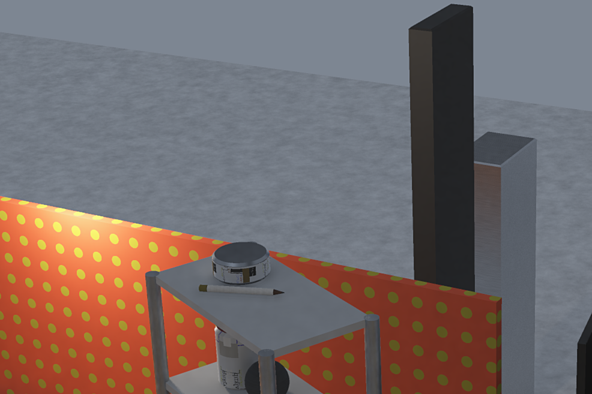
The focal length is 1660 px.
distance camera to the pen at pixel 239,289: 238 centimetres.
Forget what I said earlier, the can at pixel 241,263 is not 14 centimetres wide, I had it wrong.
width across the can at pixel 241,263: 8 centimetres.
